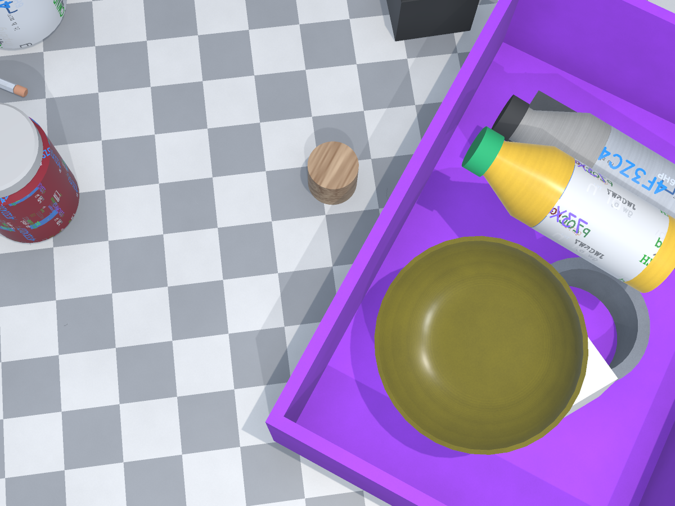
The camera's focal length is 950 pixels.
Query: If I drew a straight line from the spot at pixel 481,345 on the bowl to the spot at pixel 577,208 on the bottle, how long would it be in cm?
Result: Roughly 10.9 centimeters
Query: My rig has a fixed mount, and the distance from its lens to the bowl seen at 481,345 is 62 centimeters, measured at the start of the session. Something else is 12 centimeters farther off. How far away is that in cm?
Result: 74 centimeters
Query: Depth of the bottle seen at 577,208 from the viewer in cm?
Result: Roughly 58.8 centimeters
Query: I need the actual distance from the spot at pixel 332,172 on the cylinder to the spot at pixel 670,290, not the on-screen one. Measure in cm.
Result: Roughly 27.3 centimeters
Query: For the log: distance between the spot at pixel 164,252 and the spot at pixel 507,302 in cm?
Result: Roughly 26.9 centimeters
